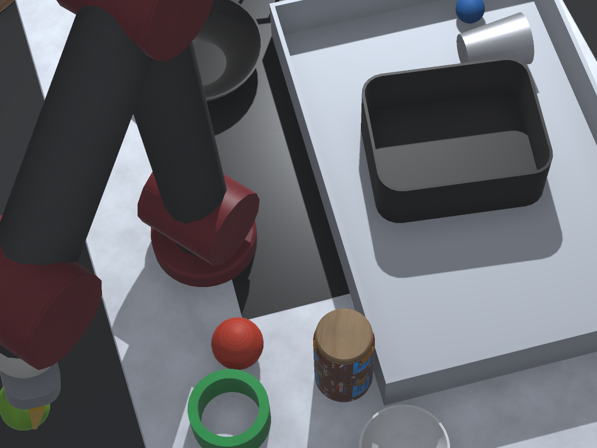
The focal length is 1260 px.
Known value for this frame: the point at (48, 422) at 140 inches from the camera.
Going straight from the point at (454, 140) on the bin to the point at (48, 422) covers 65.8 inches.
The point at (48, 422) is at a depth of 140 inches.
